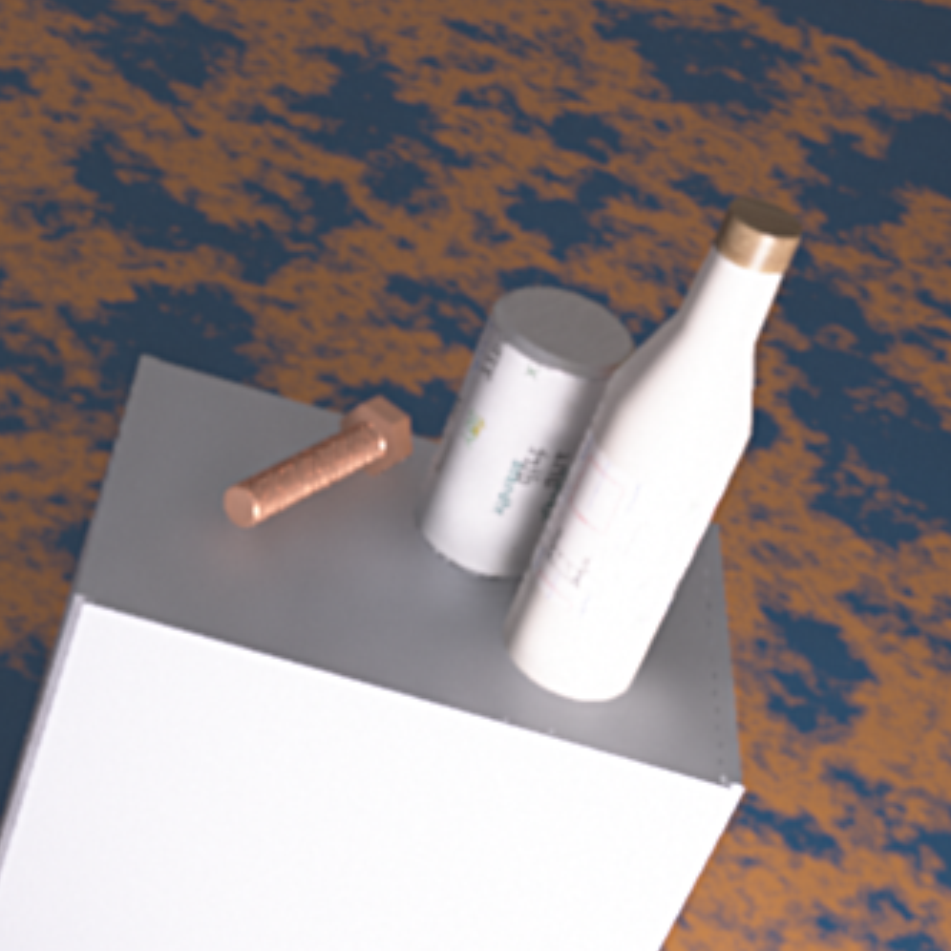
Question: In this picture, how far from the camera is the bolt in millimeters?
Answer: 1092 millimeters.

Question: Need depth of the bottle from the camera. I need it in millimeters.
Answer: 974 millimeters.

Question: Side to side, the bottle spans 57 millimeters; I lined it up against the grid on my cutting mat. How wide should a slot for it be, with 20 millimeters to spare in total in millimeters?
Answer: 77 millimeters.

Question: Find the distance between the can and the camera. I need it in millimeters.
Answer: 1036 millimeters.

